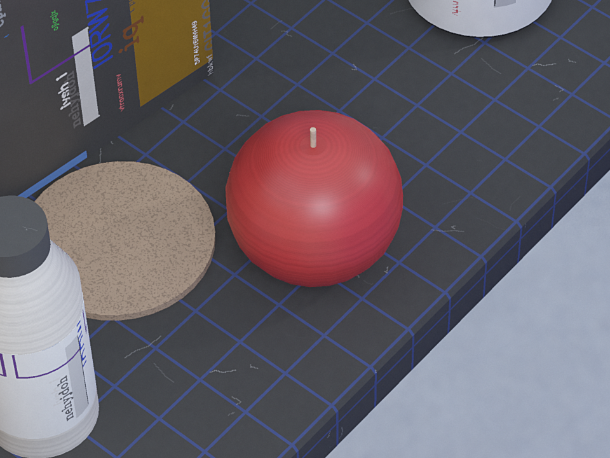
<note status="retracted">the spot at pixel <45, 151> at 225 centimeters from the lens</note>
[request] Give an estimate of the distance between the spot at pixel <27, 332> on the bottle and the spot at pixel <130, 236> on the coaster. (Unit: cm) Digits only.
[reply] 14.4
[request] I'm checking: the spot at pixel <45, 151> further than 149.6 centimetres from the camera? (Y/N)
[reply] N
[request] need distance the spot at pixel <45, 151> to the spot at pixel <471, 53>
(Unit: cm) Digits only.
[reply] 21.2
